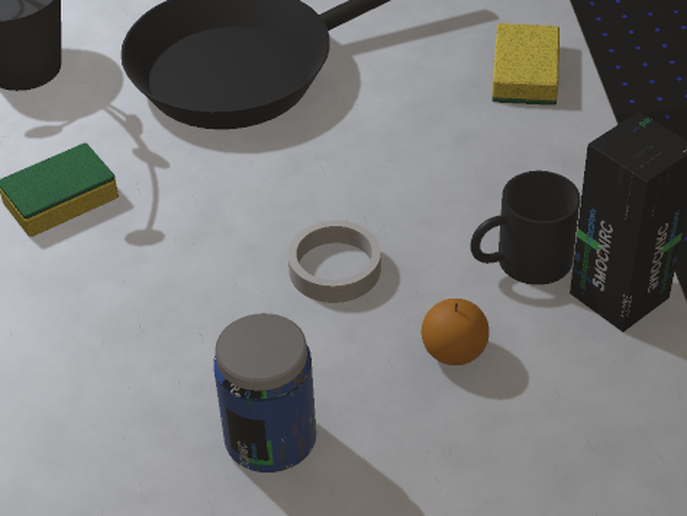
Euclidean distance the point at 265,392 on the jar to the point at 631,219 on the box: 0.364 m
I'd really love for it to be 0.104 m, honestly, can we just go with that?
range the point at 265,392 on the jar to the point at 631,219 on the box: 0.364 m
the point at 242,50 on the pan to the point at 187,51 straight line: 0.066 m
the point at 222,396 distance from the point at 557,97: 0.616 m
